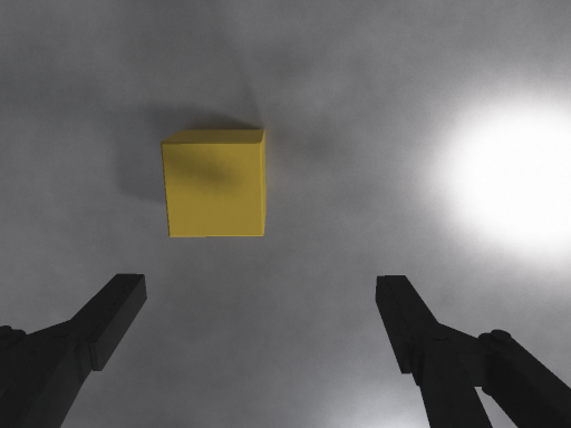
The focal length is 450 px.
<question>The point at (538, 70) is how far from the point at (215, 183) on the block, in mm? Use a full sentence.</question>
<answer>The vector from the point at (215, 183) on the block to the point at (538, 70) has a length of 185 millimetres.</answer>
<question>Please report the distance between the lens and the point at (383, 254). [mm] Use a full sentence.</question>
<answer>The distance between the lens and the point at (383, 254) is 275 millimetres.</answer>
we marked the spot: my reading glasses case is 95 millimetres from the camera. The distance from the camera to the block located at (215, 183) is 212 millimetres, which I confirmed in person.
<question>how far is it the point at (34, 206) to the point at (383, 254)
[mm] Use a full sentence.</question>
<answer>From the point at (34, 206) to the point at (383, 254) it is 211 millimetres.</answer>
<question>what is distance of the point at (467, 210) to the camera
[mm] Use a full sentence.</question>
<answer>The distance between the lens and the point at (467, 210) is 267 millimetres.</answer>
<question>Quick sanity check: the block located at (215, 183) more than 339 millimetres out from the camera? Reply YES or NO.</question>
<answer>NO</answer>
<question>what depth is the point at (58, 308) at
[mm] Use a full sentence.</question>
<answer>The z-distance from the camera to the point at (58, 308) is 283 millimetres.</answer>
